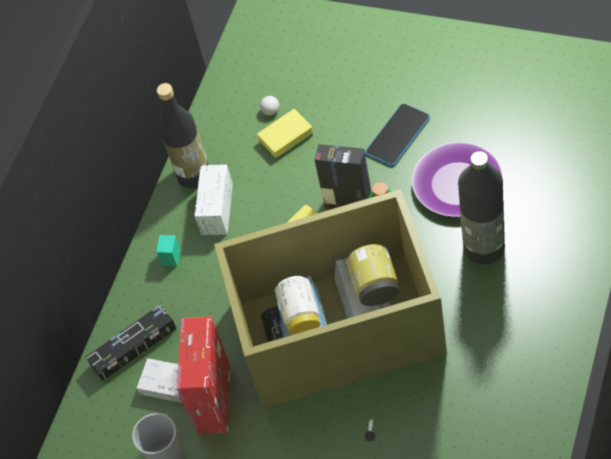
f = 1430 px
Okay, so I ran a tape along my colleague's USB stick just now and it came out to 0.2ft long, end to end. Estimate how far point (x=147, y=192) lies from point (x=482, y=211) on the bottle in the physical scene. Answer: 3.6ft.
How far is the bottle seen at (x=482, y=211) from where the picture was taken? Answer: 9.1ft.
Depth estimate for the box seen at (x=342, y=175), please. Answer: 9.7ft.
